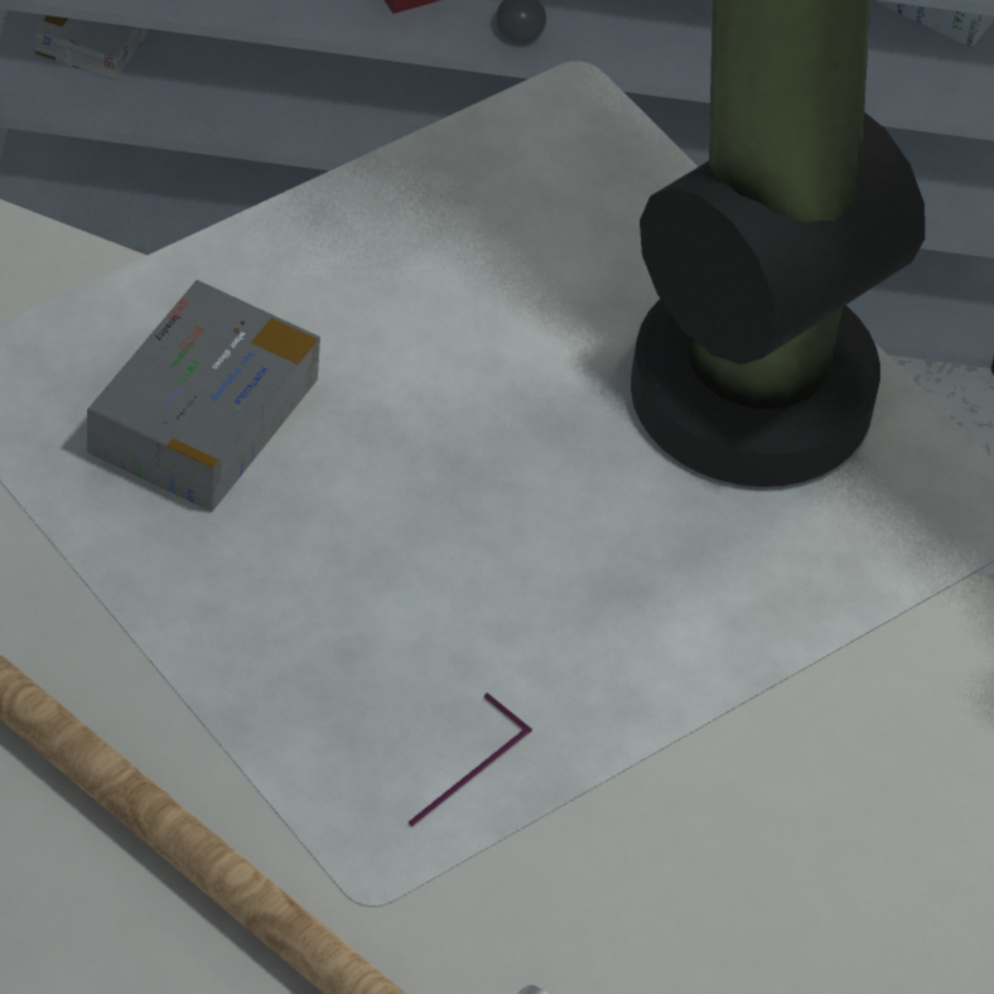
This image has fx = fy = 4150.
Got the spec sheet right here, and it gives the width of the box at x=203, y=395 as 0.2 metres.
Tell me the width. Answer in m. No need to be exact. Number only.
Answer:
0.2
